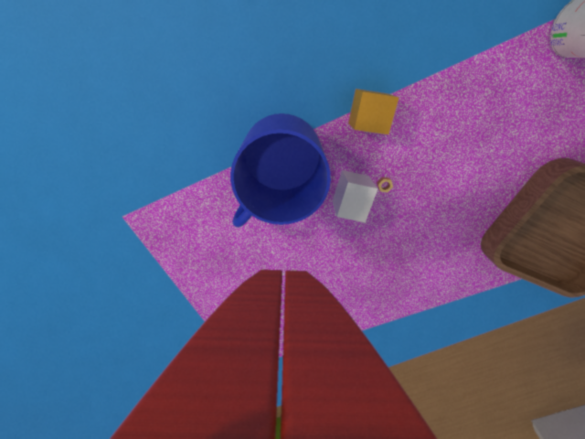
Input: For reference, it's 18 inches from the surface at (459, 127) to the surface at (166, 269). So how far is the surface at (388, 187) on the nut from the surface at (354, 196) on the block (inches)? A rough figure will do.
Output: 3 inches.
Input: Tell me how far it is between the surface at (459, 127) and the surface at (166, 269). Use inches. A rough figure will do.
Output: 18 inches.
